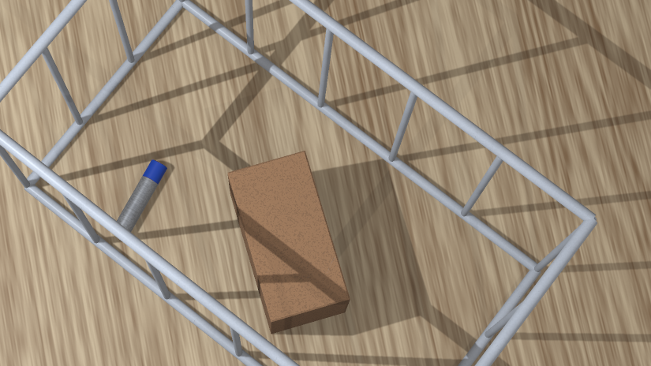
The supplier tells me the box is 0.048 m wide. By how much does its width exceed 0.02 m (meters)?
0.028 m
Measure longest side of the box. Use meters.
0.098 m
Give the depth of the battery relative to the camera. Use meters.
0.995 m
